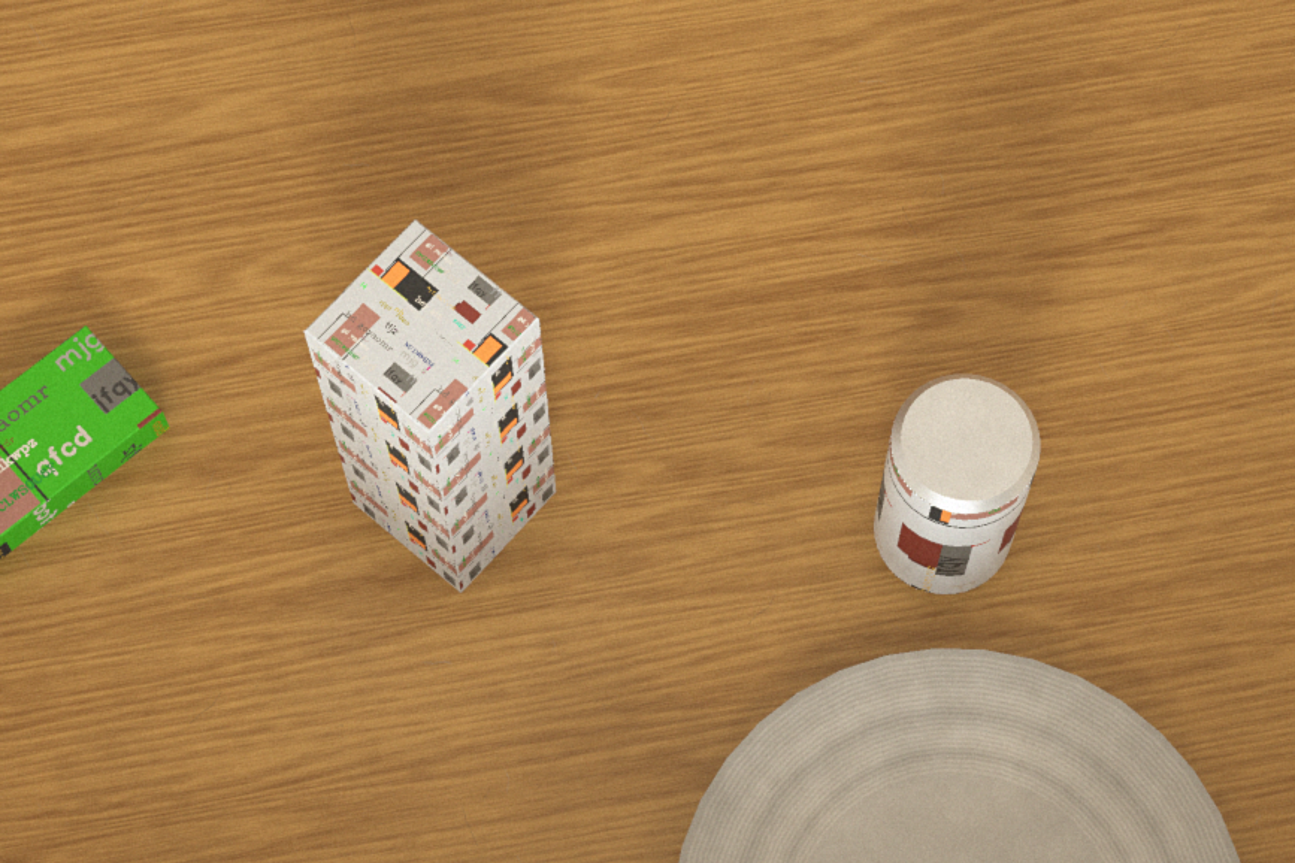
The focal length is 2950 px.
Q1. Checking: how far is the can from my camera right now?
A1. Close to 129 cm.

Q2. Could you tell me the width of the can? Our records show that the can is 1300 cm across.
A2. I think there's been a mix-up: it looks like 6 cm, not 1300 cm.

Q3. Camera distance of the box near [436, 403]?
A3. Its depth is about 121 cm.

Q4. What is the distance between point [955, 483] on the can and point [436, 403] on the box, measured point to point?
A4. ~24 cm

